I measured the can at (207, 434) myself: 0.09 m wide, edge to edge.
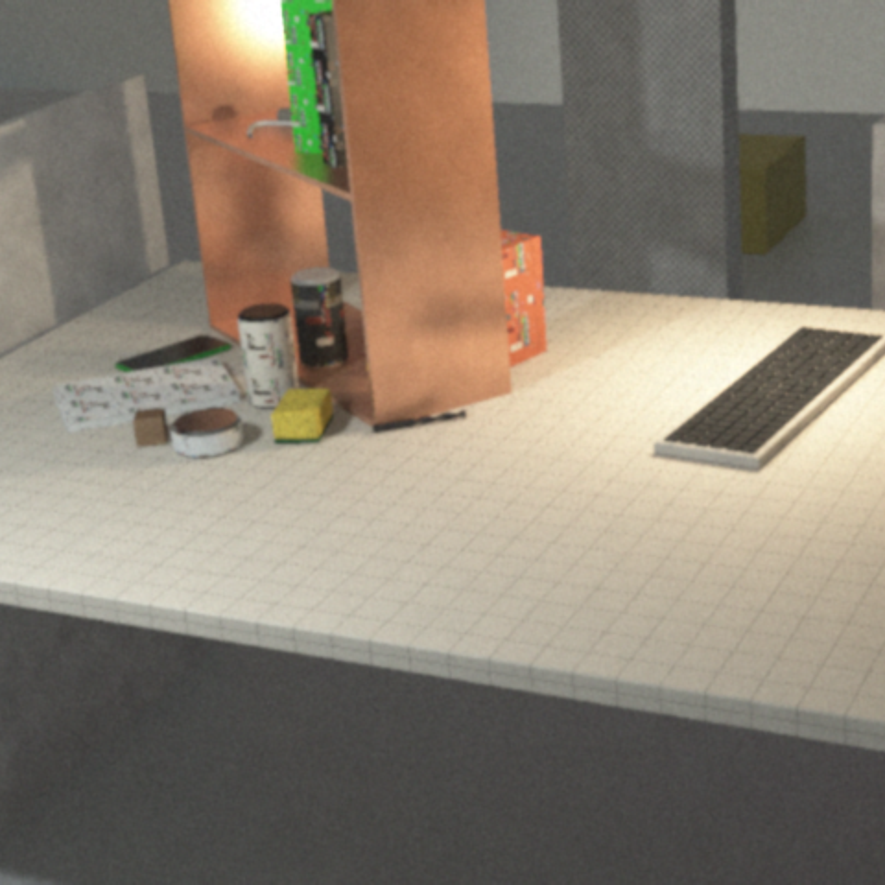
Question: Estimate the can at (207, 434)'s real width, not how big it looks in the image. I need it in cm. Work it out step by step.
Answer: True size ≈ 9.0 cm (as stated)
Answer: 9.0 cm
